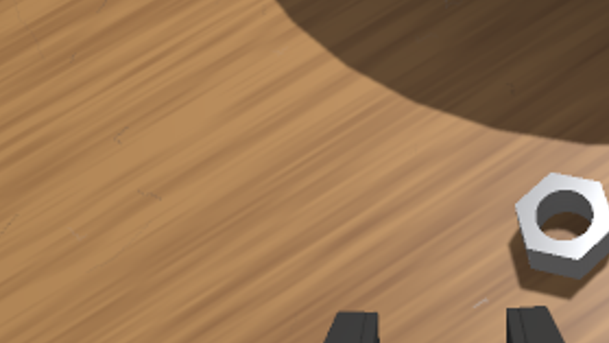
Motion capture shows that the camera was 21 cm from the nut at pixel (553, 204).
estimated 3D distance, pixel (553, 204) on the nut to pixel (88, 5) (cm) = 13.7
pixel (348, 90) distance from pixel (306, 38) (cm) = 2
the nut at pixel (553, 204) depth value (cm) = 21
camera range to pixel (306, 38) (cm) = 25.6
